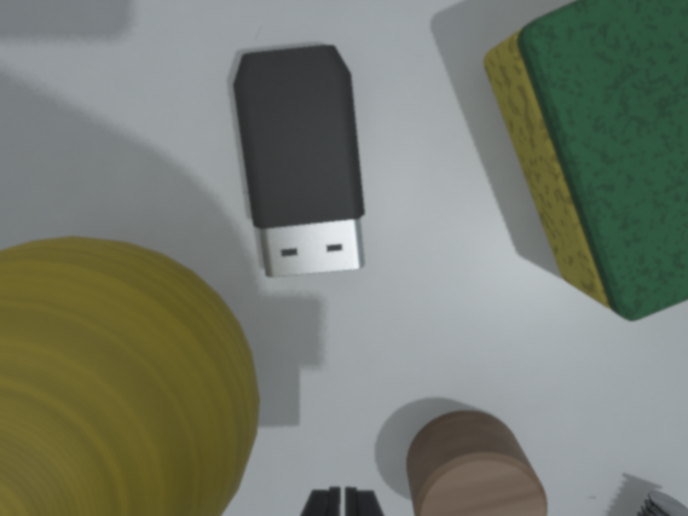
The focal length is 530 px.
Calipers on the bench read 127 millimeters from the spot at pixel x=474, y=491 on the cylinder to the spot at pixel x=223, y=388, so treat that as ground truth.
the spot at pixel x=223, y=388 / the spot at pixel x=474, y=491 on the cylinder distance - 127 millimeters
